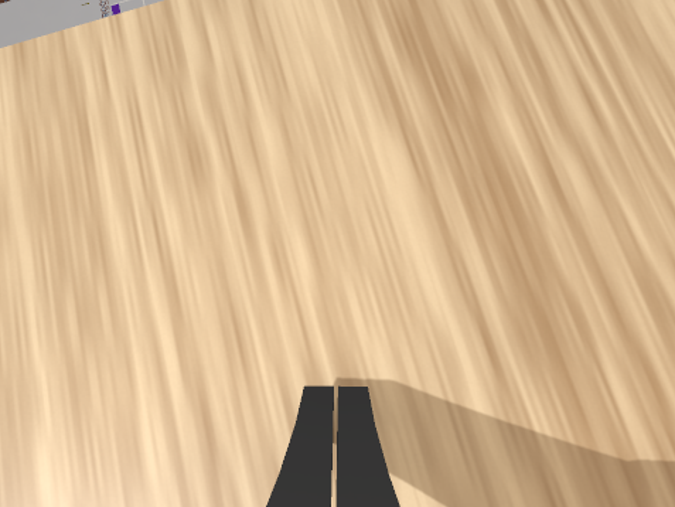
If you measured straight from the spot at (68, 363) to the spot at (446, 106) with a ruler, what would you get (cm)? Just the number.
11.1
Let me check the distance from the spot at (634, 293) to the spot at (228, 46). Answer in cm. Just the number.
12.1
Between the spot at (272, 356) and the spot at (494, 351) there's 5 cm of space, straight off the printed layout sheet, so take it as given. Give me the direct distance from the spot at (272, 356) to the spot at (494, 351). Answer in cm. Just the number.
5
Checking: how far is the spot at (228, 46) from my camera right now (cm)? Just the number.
18
